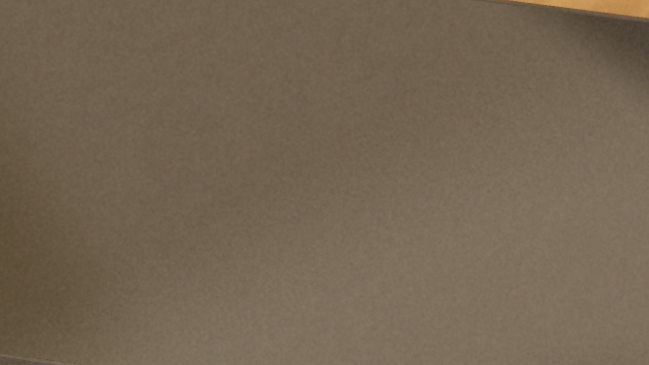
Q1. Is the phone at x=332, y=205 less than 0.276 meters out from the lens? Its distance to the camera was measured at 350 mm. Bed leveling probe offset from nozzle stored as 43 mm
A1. No

